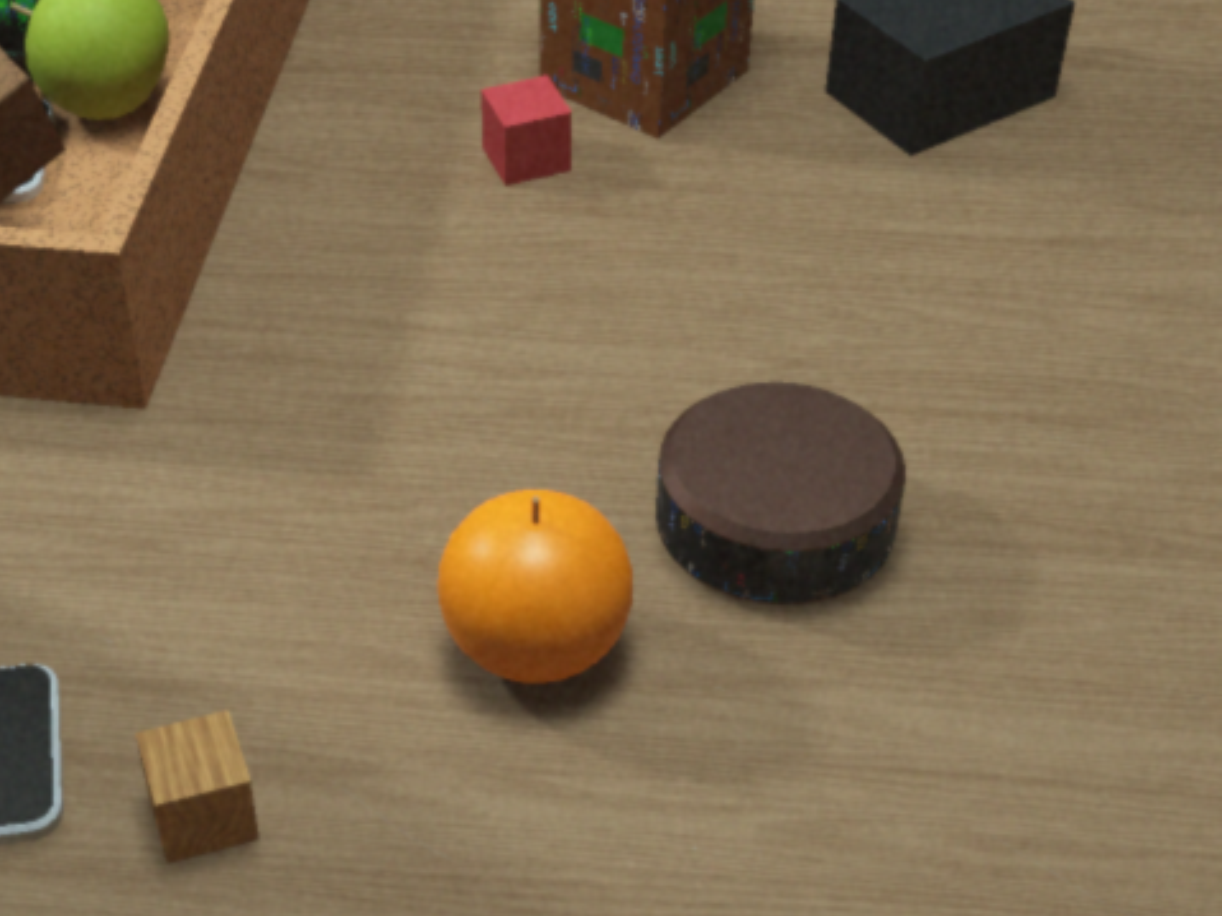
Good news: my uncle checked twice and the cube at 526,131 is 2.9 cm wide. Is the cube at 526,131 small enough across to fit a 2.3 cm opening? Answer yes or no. no
